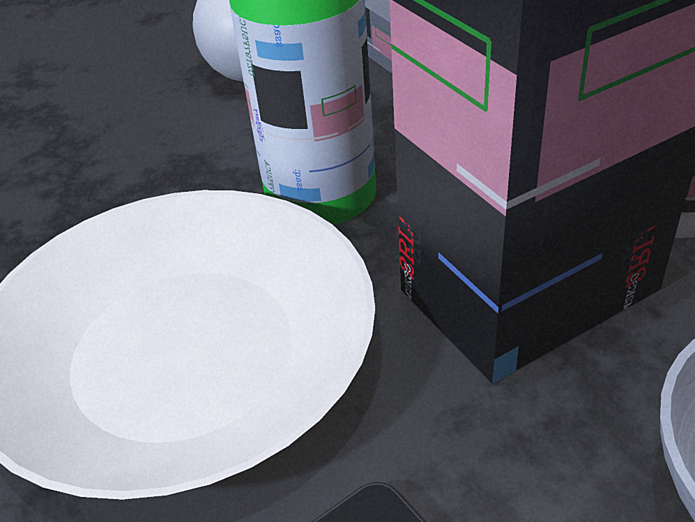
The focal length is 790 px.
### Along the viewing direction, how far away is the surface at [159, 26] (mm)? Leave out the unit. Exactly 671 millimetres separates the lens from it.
671

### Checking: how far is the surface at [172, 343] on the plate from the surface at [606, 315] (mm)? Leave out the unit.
214

